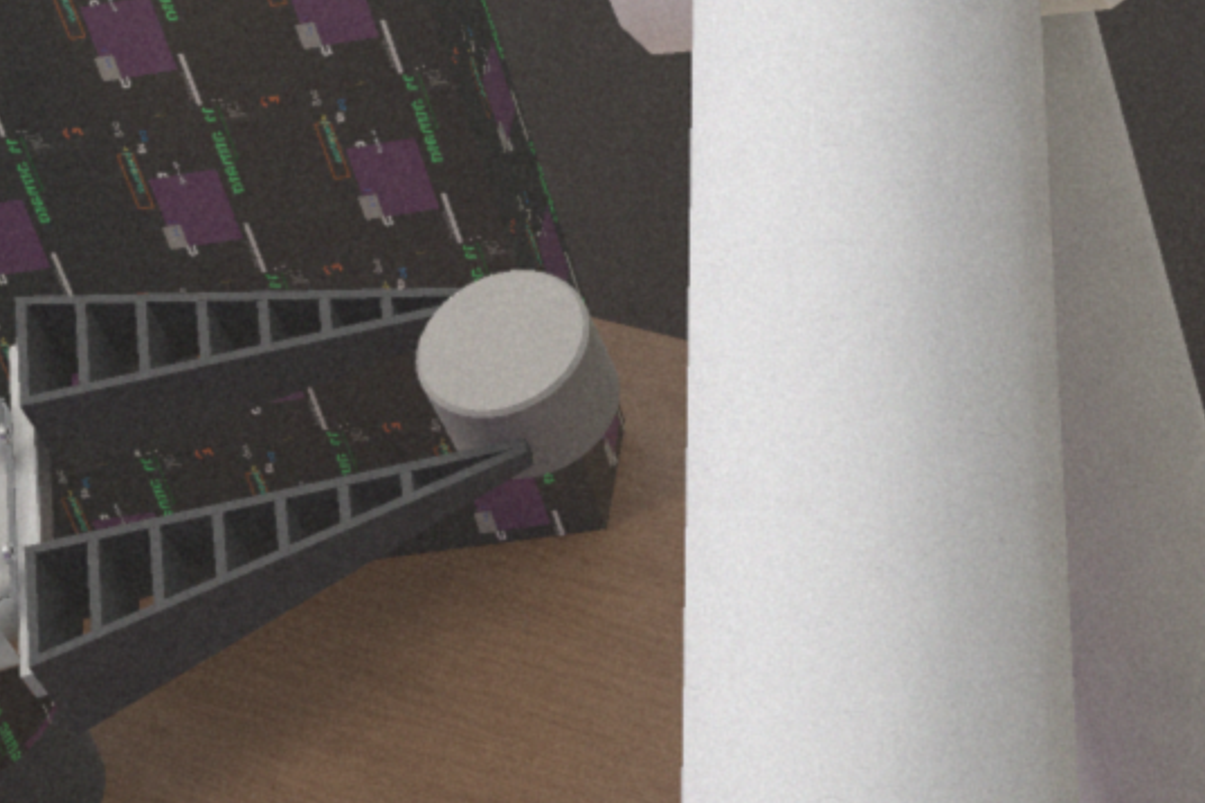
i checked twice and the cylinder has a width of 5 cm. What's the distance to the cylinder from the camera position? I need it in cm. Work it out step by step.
Real size ≈ 5.0 cm (given)
Opposite edges: (439, 414), (596, 335)
Size in the image = √((596 - 439)² + (414 - 335)²) = 176 px
Focal length ≈ 4090 px
Depth = focal length · real size / size in the image = 4090 · 5.0 / 176 = 116.2 cm
